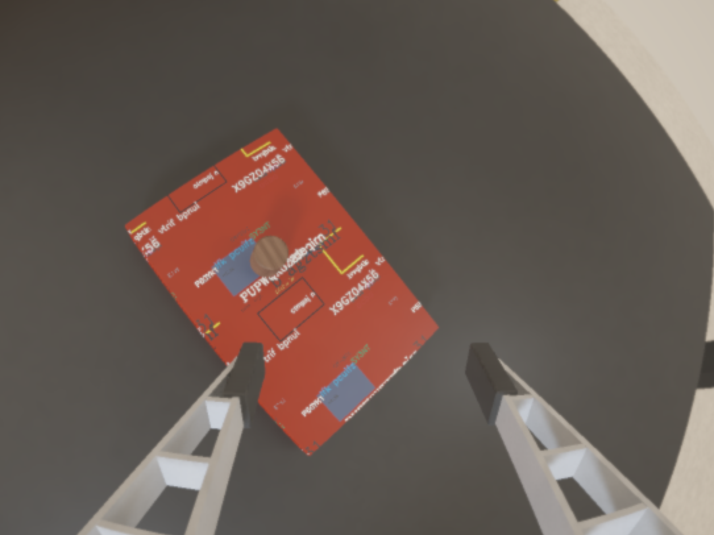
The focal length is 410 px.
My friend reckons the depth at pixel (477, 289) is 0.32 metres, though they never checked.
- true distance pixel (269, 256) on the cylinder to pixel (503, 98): 0.336 metres.
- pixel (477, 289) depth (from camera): 0.331 metres.
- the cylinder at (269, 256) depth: 0.225 metres.
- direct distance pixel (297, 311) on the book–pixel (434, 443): 0.148 metres.
